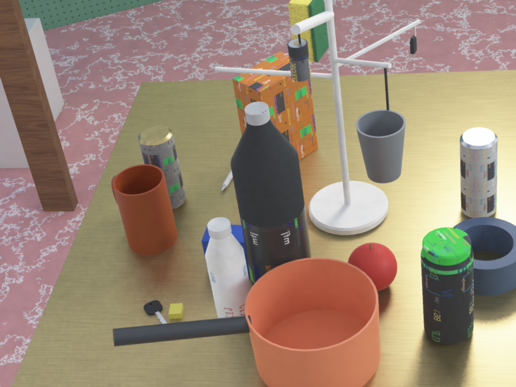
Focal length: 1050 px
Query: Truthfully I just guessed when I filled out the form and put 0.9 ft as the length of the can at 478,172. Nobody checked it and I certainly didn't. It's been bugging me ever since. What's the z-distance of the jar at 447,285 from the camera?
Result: The depth is 4.3 ft.
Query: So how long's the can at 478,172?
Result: Around 0.4 ft, longest side.
